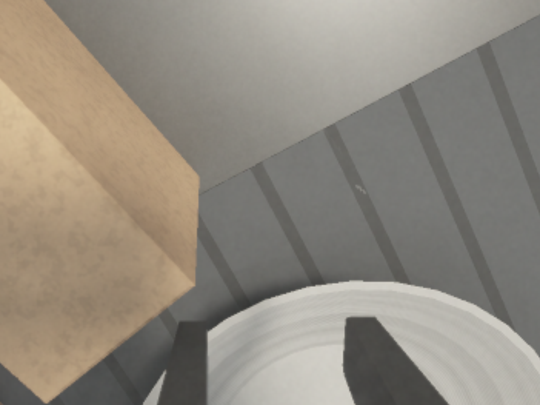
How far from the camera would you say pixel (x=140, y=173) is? approximately 11.5 centimeters
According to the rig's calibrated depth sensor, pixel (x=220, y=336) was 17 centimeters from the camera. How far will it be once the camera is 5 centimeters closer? 12 centimeters
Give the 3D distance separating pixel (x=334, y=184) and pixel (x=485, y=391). approximately 9.7 centimeters
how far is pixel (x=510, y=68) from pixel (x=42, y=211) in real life approximately 15.9 centimeters
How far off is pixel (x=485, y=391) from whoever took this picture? approximately 20.2 centimeters
